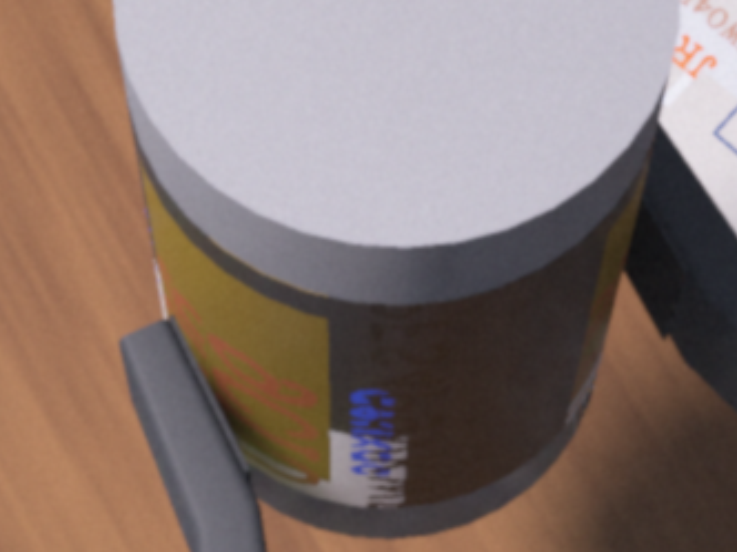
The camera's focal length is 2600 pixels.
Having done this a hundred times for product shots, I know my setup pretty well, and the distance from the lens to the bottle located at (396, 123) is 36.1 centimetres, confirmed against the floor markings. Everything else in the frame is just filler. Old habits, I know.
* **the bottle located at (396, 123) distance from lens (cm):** 36.1
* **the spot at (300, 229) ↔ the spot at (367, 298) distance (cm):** 2.1
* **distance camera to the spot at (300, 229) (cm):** 35.5
